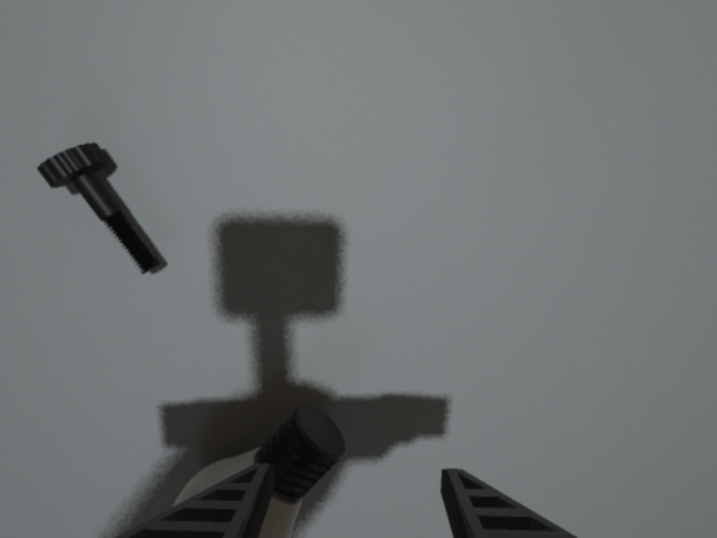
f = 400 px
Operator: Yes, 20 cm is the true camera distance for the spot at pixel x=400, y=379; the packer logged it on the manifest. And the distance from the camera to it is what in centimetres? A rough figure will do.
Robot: 20
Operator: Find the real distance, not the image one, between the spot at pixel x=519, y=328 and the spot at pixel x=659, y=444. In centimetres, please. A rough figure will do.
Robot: 13
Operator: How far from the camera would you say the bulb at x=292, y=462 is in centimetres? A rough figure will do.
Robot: 16
